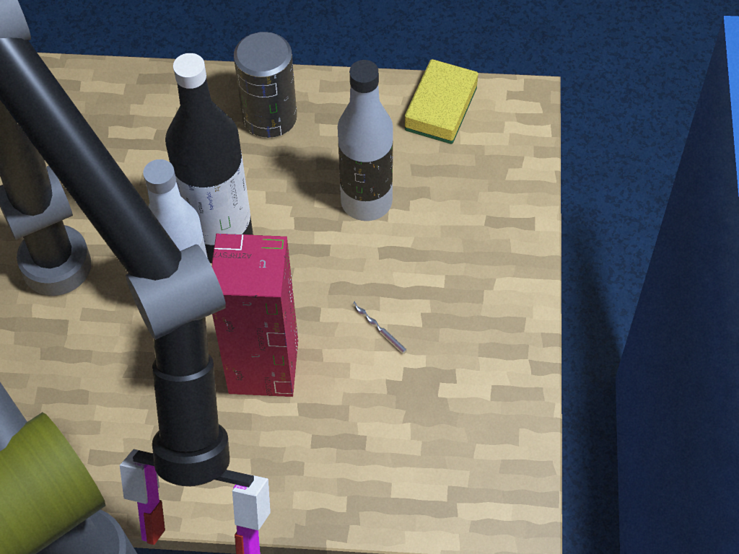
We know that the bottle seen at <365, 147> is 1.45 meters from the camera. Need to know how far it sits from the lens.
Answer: 1.45 meters
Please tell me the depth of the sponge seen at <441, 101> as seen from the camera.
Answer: roughly 1.61 meters
